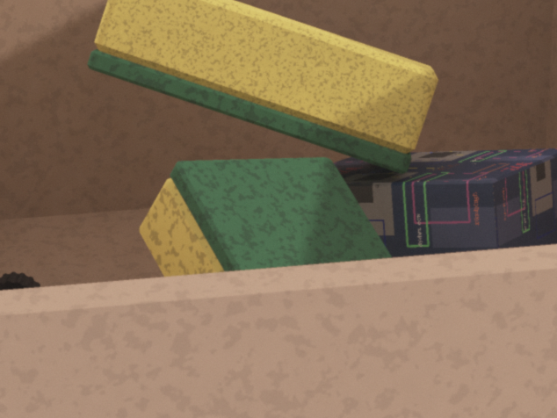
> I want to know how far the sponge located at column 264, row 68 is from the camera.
0.754 metres, roughly.
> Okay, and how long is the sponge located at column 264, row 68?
0.1 metres.
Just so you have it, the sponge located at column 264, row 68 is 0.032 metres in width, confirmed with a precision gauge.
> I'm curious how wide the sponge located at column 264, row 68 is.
0.032 metres
